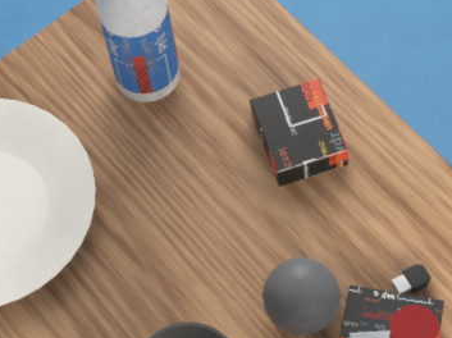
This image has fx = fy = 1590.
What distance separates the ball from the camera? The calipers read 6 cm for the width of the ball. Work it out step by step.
Real size ≈ 6.0 cm (from the question)
Endpoints: (263, 296), (339, 296)
Size in the image = 339 - 263 = 76 px
Distance = focal length × real size / size in the image = 1590 × 6.0 / 76 = 125.5 cm
